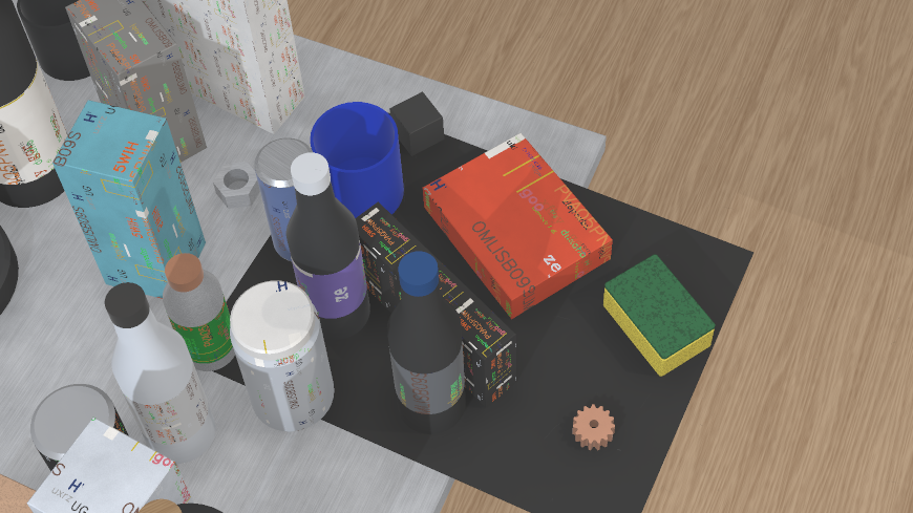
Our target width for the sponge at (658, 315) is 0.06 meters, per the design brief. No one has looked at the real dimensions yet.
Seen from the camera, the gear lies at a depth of 1.27 meters.
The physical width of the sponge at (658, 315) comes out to 0.07 meters.
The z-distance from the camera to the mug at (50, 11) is 1.53 meters.
